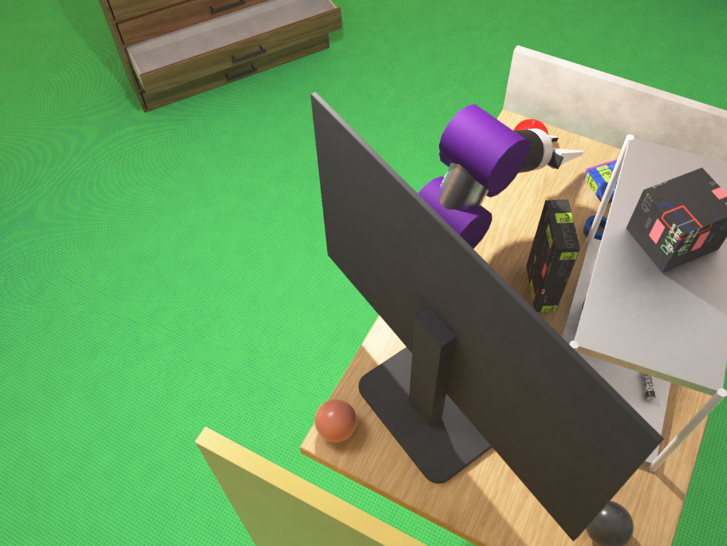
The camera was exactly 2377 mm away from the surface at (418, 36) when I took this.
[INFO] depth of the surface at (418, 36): 2377 mm.
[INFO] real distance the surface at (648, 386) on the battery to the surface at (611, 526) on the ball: 200 mm.
